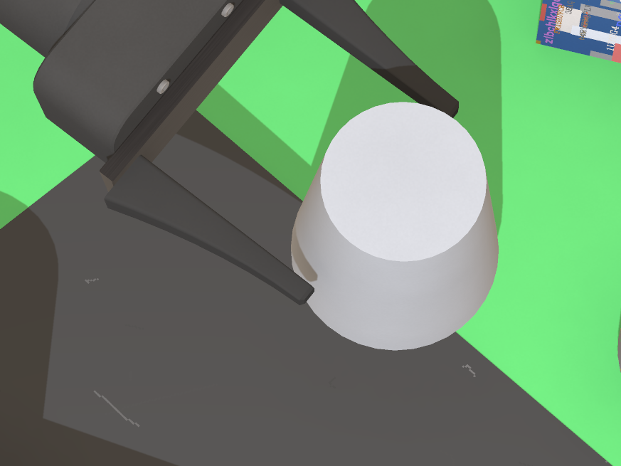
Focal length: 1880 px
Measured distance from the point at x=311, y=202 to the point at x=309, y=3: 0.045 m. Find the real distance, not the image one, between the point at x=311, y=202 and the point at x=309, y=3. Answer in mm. 45 mm
